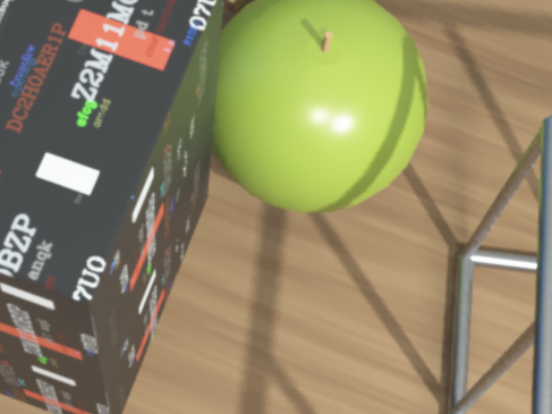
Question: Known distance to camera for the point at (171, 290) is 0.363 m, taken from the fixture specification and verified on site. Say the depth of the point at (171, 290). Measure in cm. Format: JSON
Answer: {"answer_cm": 36.3}

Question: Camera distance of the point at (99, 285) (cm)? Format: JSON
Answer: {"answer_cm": 24}

